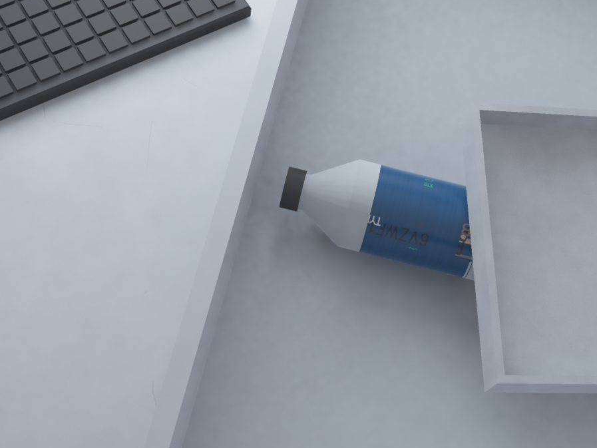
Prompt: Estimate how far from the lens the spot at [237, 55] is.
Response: 1029mm

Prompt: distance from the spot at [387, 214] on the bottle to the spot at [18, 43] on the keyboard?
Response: 314mm

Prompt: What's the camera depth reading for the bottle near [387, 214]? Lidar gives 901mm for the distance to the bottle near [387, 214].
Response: 901mm

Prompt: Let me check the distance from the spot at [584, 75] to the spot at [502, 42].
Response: 71mm

